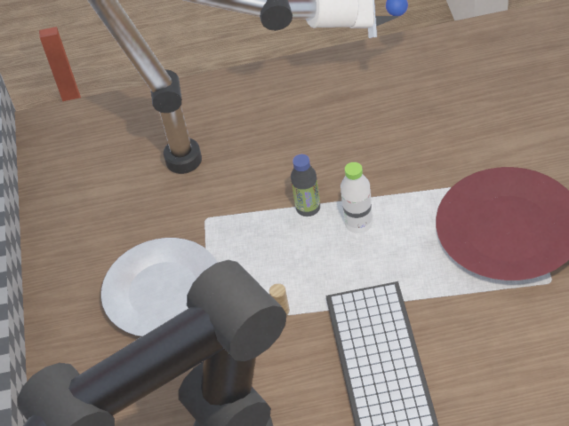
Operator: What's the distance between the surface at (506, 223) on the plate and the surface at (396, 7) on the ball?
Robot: 0.43 m
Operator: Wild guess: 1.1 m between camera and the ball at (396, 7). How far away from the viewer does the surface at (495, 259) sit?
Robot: 2.1 m
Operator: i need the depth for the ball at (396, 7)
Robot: 2.1 m
